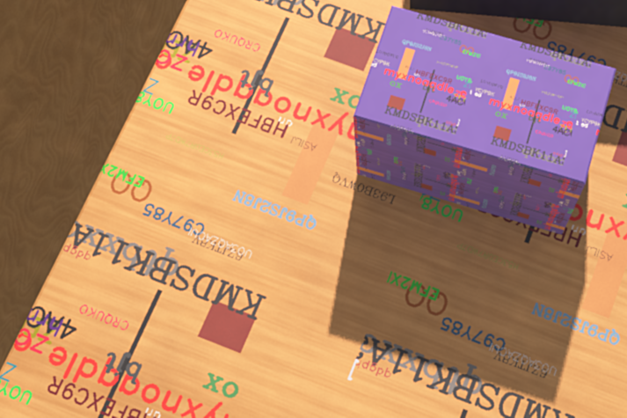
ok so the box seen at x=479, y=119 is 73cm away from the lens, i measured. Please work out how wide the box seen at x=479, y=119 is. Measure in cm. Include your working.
Depth ≈ 73.0 cm (from the question)
Opposite edges: (363, 87), (592, 152)
Size in the image = sqrt((592 - 363)^2 + (152 - 87)^2) = 238 px
Focal length ≈ 1250 px
Physical size = depth * size in the image / focal length = 73.0 * 238 / 1250 = 13.9 cm
